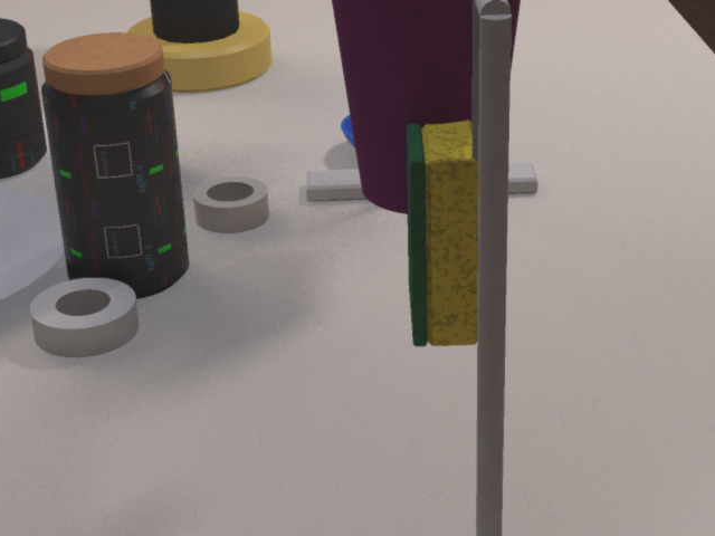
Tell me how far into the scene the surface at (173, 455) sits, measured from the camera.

28.8 inches.

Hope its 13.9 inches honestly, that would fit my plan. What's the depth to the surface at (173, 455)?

28.8 inches.

